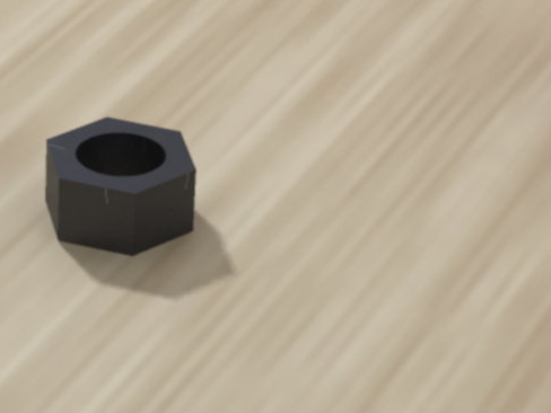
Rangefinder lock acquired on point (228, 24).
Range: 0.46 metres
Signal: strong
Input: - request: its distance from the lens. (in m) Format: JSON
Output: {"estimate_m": 0.46}
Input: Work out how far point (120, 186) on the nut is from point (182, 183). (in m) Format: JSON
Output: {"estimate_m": 0.01}
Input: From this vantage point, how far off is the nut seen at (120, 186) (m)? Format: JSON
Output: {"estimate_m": 0.39}
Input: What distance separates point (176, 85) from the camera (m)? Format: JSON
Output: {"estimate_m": 0.44}
